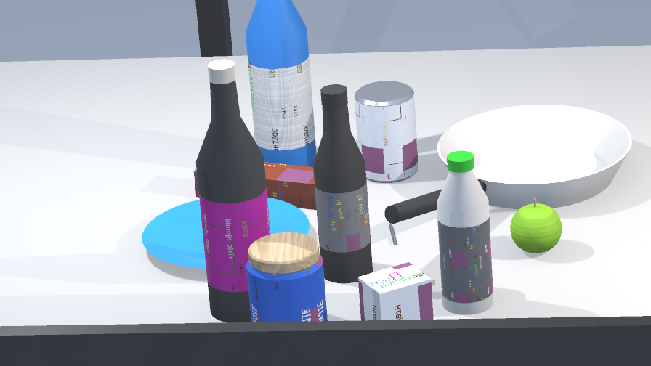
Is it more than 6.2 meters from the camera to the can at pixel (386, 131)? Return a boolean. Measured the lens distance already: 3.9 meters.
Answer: False
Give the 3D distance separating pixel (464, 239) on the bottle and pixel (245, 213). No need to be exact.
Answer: 0.3 meters
